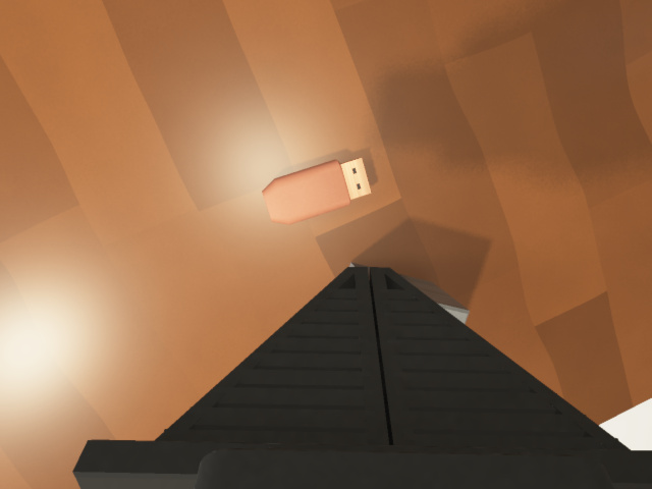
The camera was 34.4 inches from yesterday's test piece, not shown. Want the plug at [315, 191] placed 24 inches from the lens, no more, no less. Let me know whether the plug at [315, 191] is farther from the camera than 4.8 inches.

yes

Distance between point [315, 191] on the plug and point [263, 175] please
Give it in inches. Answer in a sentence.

Measured point to point, point [315, 191] on the plug and point [263, 175] are 0.9 inches apart.

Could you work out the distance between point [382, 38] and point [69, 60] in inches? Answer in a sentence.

The segment joining point [382, 38] and point [69, 60] has a length of 4.4 inches.

